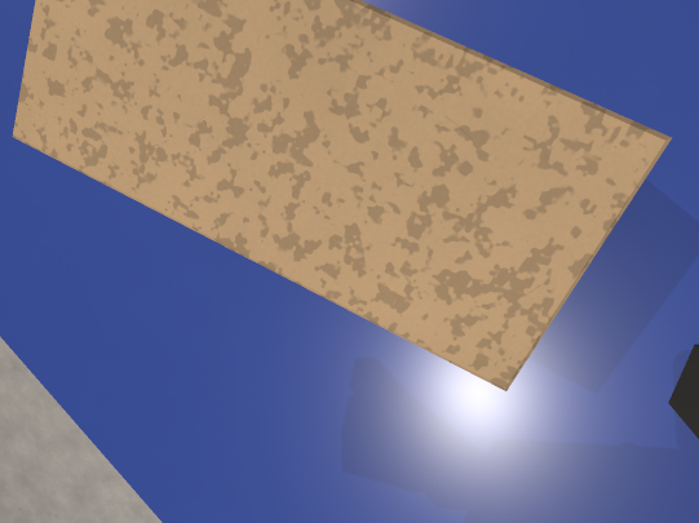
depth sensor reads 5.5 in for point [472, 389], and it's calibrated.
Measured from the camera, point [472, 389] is 5.5 in away.
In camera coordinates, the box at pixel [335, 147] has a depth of 3.1 in.
